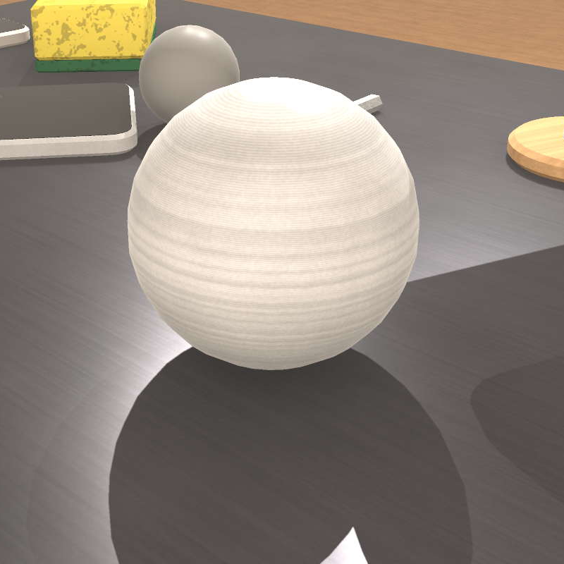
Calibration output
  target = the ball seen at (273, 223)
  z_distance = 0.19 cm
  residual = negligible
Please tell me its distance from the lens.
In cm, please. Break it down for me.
0.19 cm can't be right, so I'll go by the picture.
Actual size: about 6.6 cm
Edges: (127, 223), (419, 223)
Apparent size = 419 - 127 = 292 px
Focal length: about 1010 px
Distance = focal length * actual size / apparent size = 1010 * 6.6 / 292 = 22.8 cm
